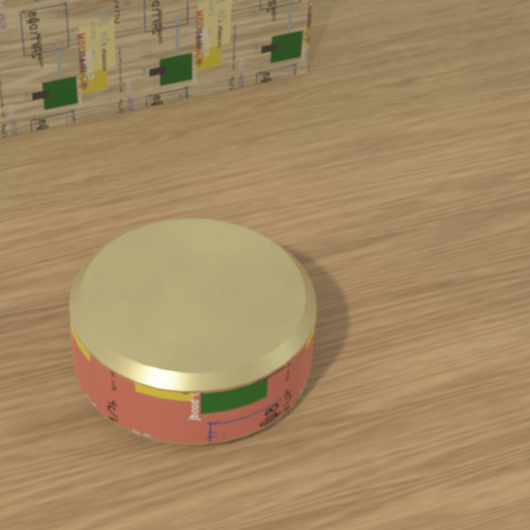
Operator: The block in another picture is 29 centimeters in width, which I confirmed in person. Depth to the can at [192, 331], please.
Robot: About 43.6 centimeters.
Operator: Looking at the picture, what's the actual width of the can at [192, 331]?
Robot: About 8.1 centimeters.
